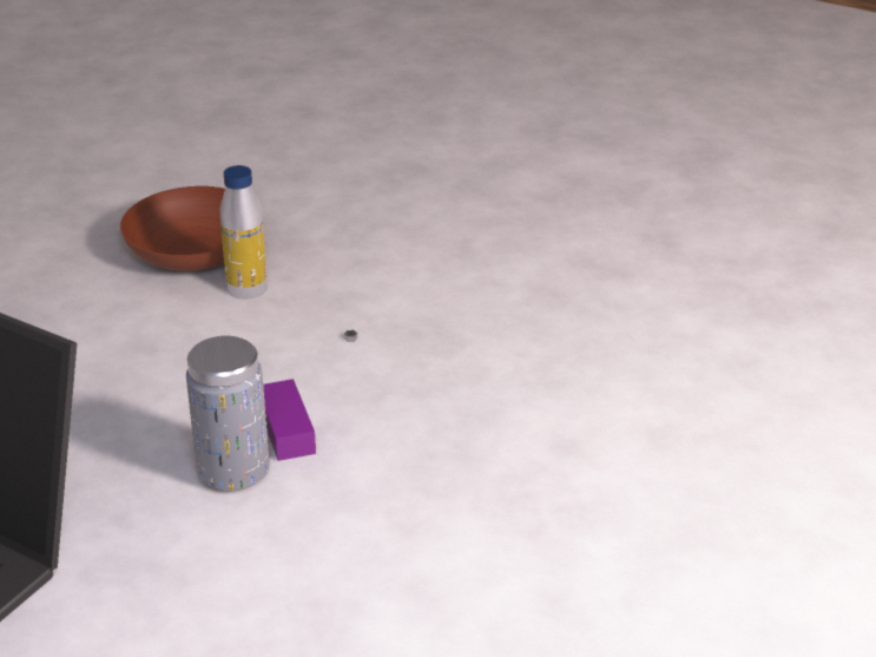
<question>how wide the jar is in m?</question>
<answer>0.07</answer>
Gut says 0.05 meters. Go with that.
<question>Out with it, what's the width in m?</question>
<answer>0.07</answer>
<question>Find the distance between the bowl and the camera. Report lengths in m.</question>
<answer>1.85</answer>
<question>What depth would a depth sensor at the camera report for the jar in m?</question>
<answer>1.4</answer>
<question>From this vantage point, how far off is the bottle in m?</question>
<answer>1.68</answer>
